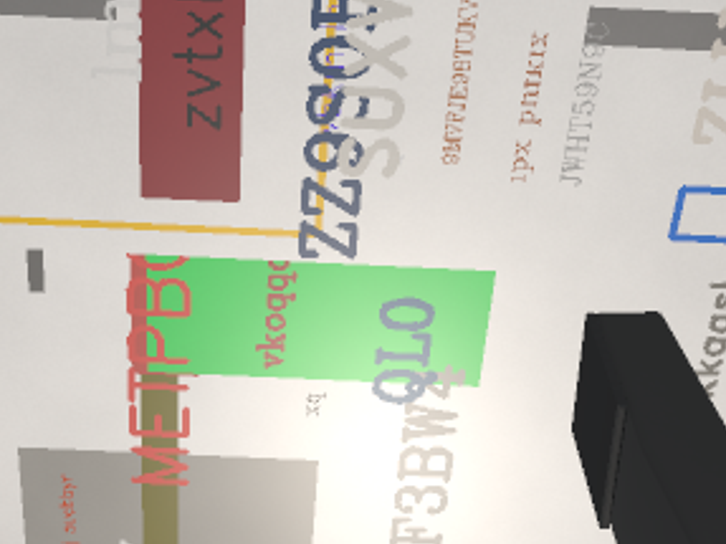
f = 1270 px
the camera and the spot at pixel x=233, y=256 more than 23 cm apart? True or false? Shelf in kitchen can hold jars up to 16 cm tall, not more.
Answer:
True
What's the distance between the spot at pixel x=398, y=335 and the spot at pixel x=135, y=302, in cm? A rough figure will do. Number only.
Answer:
6
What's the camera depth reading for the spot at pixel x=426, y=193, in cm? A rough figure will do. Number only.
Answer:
27
